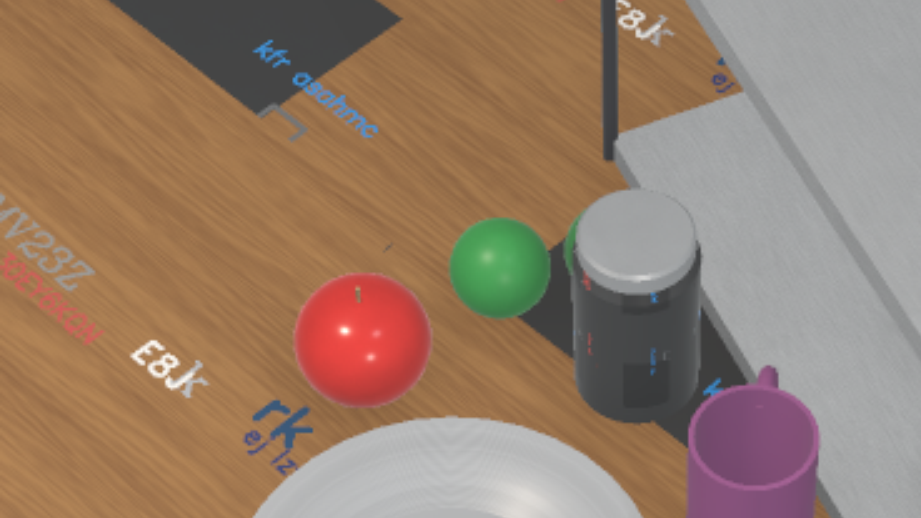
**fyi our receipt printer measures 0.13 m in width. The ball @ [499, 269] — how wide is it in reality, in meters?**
0.06 m

